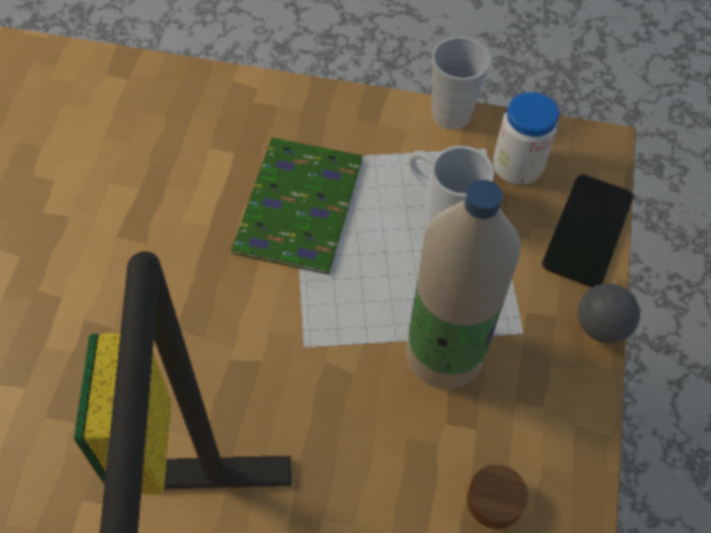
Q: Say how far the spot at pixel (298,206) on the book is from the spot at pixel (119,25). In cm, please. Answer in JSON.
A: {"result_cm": 165}
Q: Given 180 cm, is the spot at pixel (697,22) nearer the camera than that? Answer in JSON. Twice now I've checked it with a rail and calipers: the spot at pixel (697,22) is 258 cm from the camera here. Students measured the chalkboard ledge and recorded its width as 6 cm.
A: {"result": false}
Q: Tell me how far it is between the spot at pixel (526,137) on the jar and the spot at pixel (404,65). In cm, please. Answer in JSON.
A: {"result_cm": 146}
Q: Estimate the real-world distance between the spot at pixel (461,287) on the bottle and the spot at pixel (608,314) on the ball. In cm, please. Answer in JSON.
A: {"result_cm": 25}
